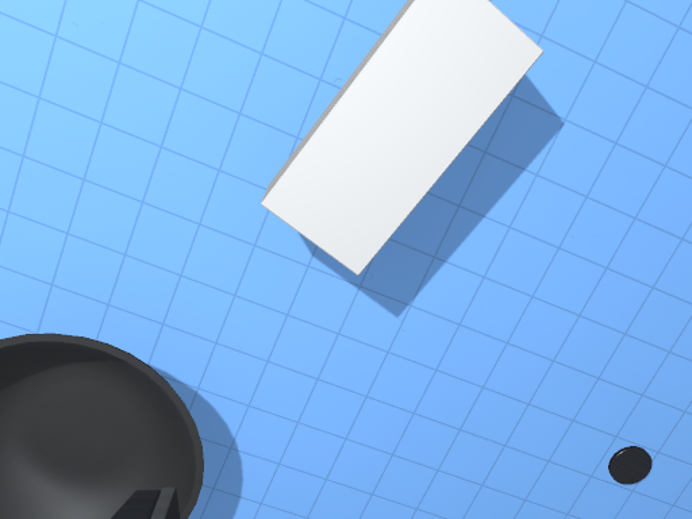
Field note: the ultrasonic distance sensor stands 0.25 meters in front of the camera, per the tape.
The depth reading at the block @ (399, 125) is 0.186 meters.
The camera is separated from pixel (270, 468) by 0.262 meters.
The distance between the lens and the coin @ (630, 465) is 0.267 meters.
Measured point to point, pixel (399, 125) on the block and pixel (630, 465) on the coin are 0.191 meters apart.
